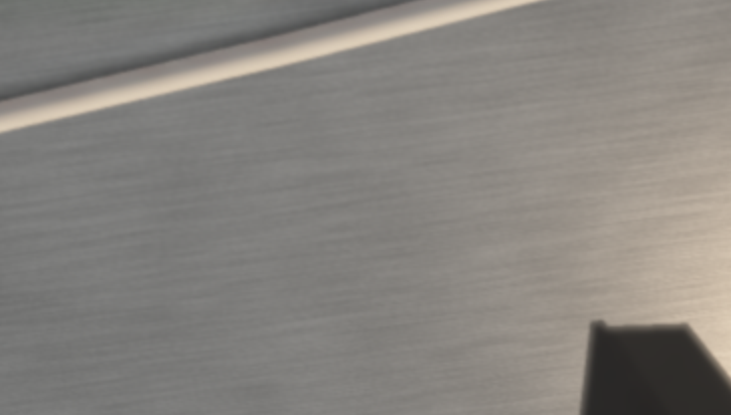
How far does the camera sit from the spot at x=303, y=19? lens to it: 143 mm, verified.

143 mm

